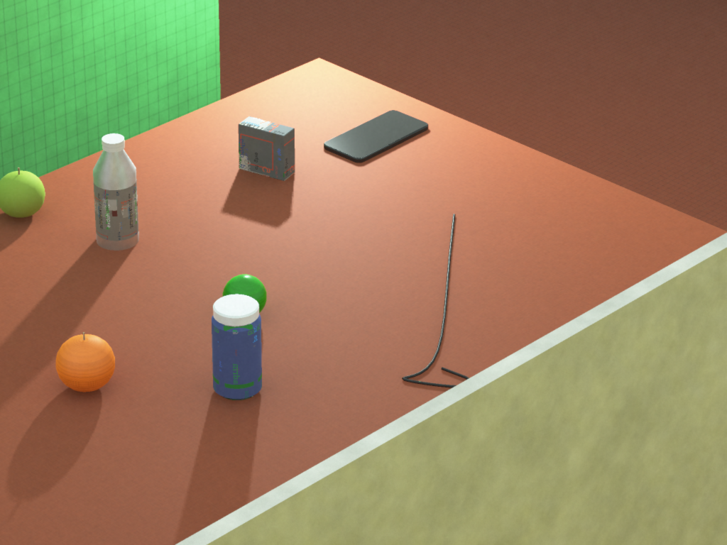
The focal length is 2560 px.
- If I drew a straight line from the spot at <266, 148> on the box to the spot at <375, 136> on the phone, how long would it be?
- 0.2m
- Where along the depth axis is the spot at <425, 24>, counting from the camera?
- 5.61m
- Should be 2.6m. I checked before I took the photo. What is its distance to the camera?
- 2.6m
